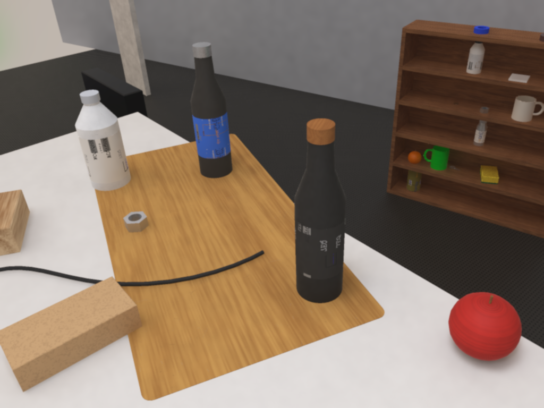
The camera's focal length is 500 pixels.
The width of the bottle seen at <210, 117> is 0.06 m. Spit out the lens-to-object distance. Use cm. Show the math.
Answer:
True span ≈ 6.0 cm (as stated)
Opposite edges: (192, 111), (226, 108)
Span in pixels = √((226 - 192)² + (111 - 108)²) = 34 px
Distance from the camera = focal length · true span / span in pixels = 500 · 6.0 / 34 = 88.2 cm
